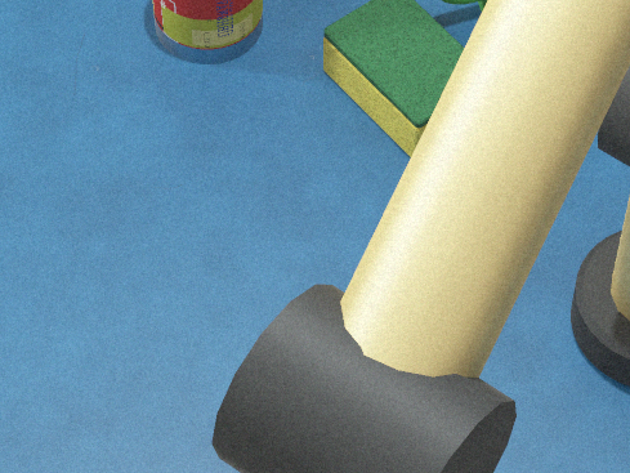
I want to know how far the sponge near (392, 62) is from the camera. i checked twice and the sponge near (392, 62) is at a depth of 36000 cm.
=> About 132.4 cm, going by the photo. Is 36000 cm a typo?
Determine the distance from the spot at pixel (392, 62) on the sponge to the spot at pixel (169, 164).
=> 14.7 cm.
